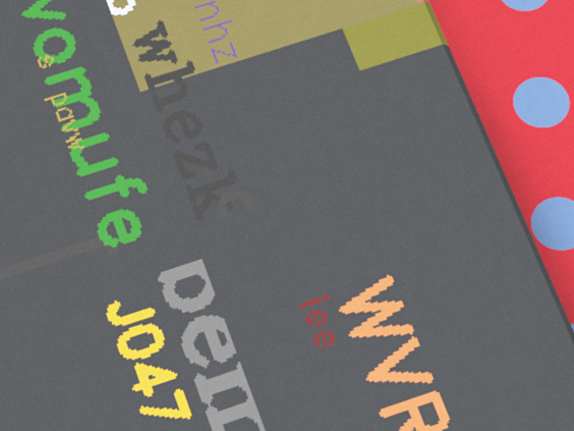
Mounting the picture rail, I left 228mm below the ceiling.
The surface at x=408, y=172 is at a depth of 251mm.
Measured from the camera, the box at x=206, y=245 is 248mm away.
